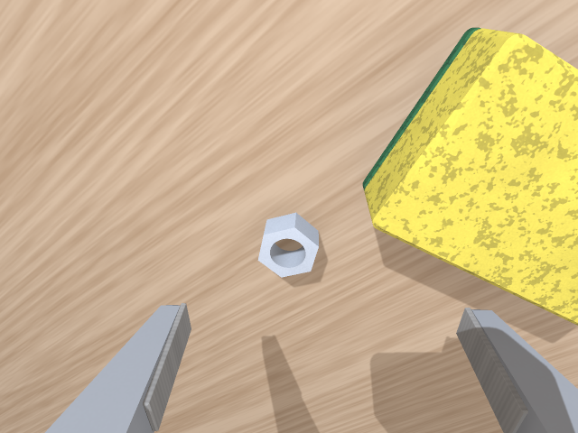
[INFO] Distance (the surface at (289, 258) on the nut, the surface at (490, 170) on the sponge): 9.6 centimetres
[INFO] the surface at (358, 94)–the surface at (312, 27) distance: 3 centimetres
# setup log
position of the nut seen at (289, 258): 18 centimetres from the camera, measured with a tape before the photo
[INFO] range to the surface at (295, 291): 20 centimetres
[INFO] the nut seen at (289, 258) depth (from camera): 18 centimetres
